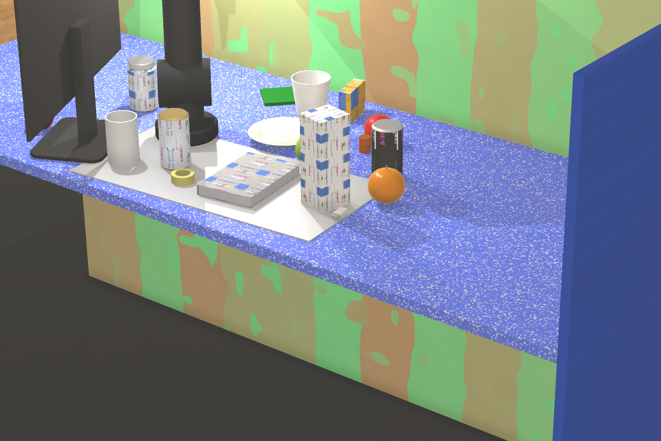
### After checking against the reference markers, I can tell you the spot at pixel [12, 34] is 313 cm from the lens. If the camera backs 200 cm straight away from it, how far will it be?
513 cm.

